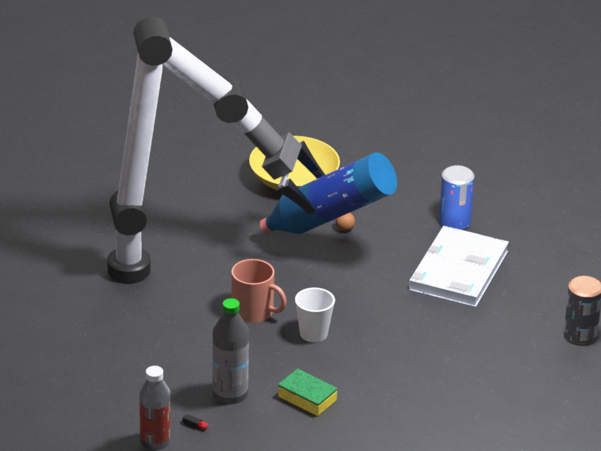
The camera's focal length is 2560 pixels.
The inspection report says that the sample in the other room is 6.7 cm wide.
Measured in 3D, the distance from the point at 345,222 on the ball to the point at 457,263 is 25 cm.
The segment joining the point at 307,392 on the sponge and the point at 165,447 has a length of 29 cm.
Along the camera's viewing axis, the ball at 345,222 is 522 cm out.
